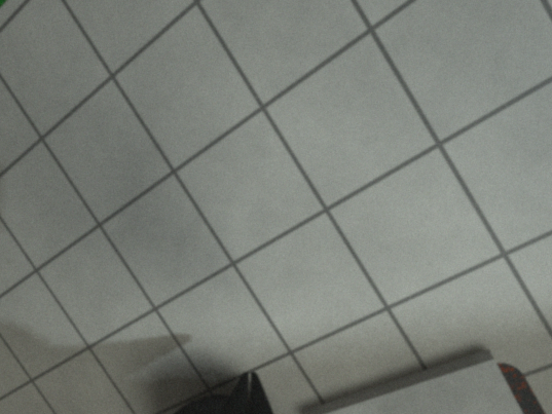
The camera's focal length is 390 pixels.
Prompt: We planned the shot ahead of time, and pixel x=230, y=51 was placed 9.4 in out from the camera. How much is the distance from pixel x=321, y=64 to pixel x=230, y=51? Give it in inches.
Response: 2.2 in

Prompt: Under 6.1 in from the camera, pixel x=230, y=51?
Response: No

